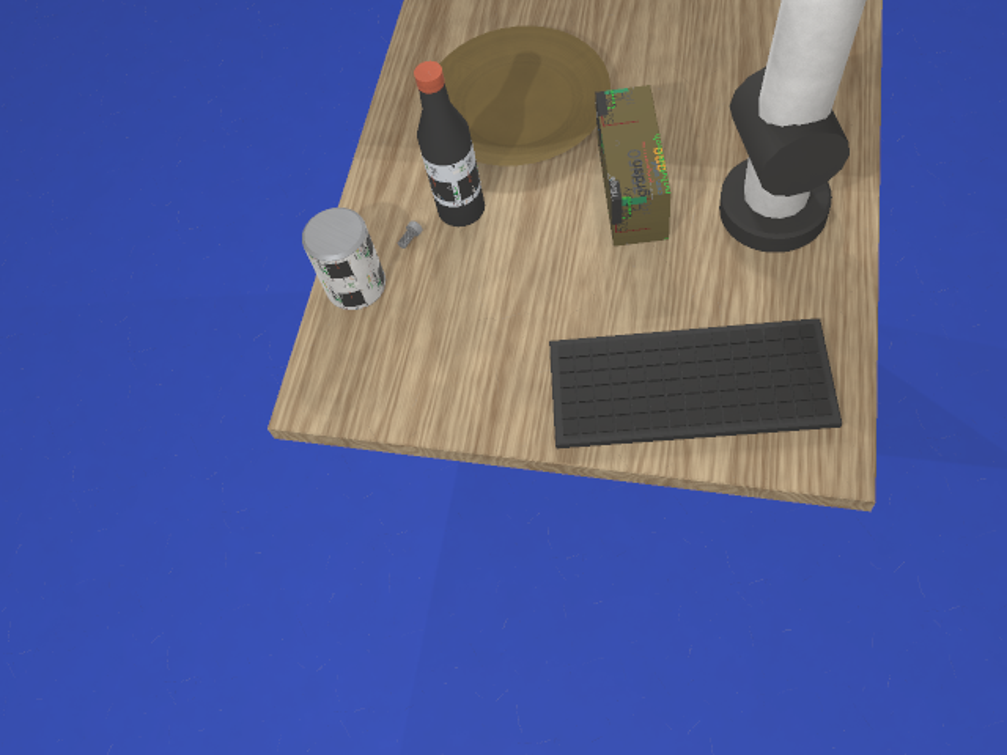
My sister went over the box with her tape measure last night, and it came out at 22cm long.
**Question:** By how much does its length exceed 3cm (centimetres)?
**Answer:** That would be 19cm.

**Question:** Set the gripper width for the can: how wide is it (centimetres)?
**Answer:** 8cm wide.

